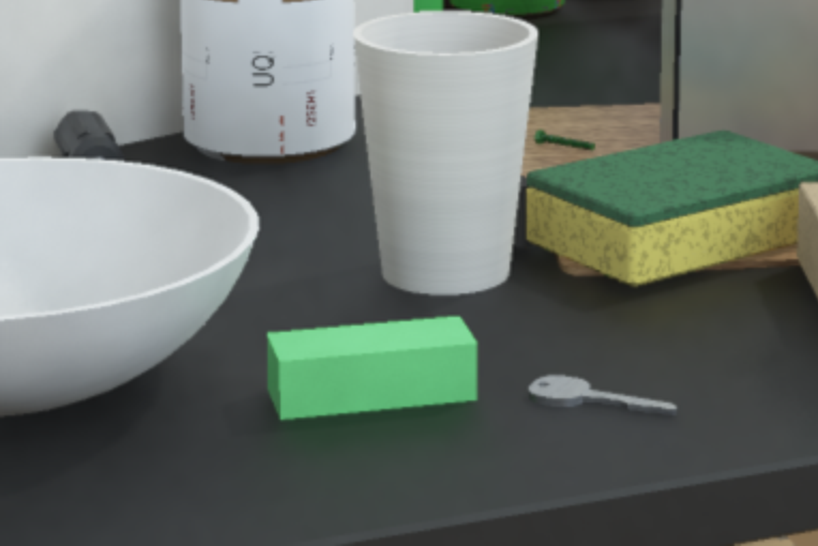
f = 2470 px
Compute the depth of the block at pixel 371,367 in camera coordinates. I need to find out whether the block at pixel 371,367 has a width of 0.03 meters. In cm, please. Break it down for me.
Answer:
Actual span ≈ 2.9 cm
Endpoints: (368, 326), (376, 407)
Apparent span = sqrt((376 - 368)^2 + (407 - 326)^2) = 81 px
Distance from the camera = focal length * actual span / apparent span = 2470 * 2.9 / 81 = 88.4 cm
